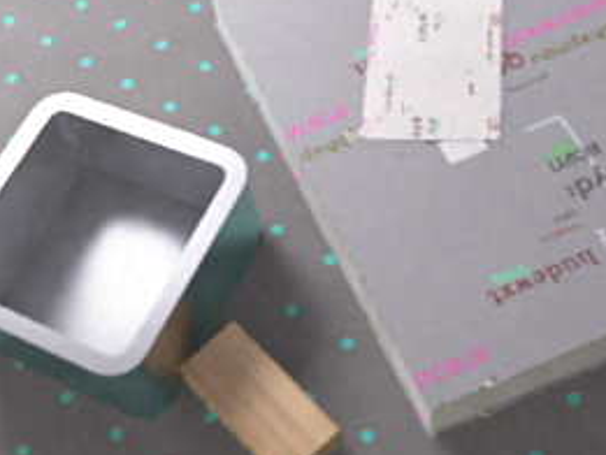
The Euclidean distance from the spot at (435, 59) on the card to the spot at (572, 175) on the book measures 77 millimeters.
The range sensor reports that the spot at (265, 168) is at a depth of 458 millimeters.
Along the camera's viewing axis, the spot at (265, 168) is 458 millimeters out.
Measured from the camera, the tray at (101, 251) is 441 millimeters away.
